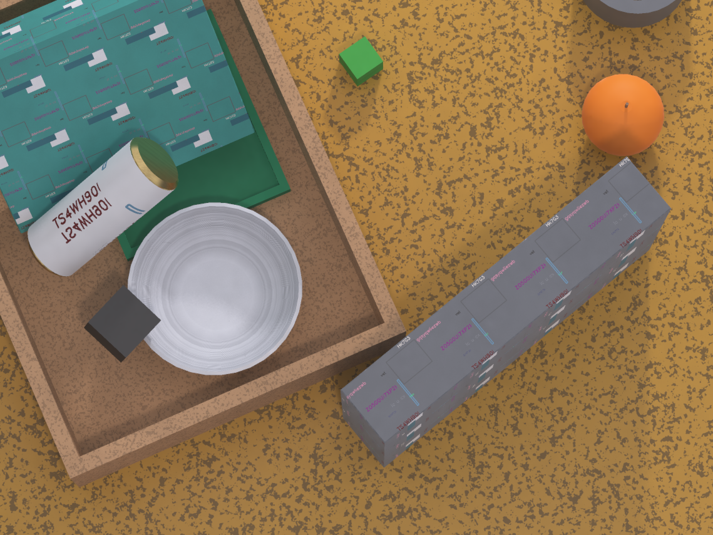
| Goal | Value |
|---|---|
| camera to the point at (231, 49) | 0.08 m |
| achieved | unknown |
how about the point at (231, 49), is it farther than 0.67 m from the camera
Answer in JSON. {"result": true}
